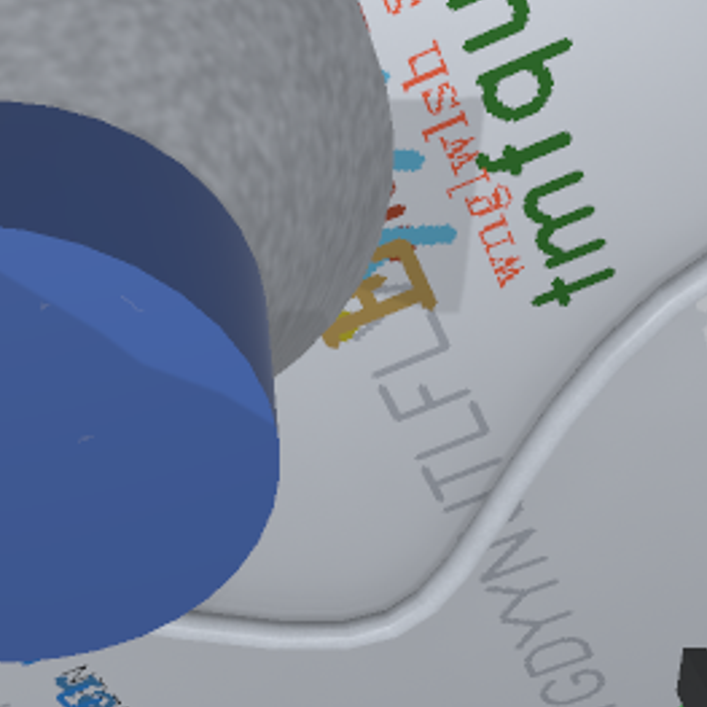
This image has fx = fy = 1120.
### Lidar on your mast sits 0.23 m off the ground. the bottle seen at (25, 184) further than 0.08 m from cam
nope

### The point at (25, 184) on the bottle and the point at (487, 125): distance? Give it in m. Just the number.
0.12

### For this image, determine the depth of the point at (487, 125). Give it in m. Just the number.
0.17

